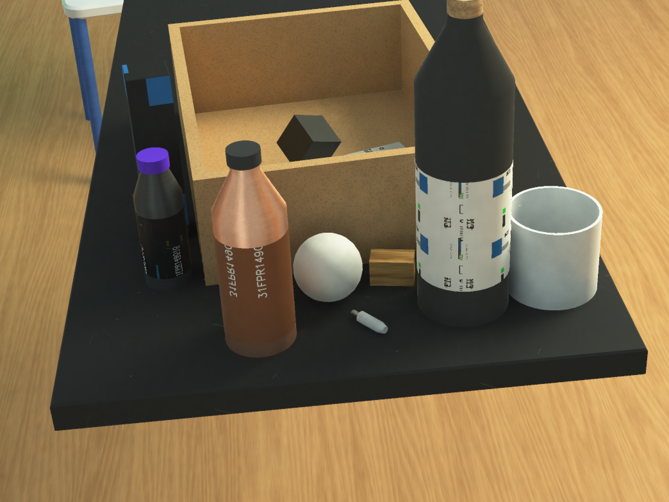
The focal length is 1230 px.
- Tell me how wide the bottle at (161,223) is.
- Looks like 4.7 cm.
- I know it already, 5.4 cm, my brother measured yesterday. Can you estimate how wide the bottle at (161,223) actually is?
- 5.4 cm wide.
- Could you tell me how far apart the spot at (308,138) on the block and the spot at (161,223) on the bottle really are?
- It comes to 25 cm.
